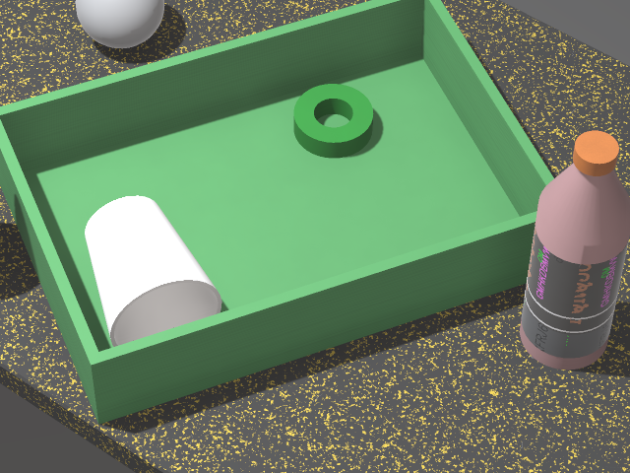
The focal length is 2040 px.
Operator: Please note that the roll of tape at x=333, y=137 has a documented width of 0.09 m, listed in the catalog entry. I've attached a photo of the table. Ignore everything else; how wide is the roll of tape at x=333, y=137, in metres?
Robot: 0.09 m
